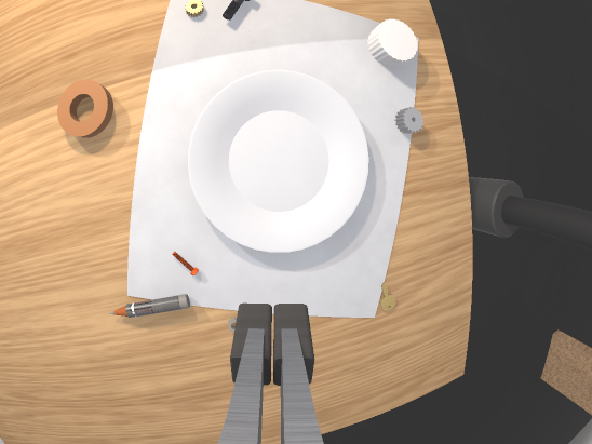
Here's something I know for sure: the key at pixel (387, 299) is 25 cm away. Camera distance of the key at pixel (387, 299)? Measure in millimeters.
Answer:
250 millimetres
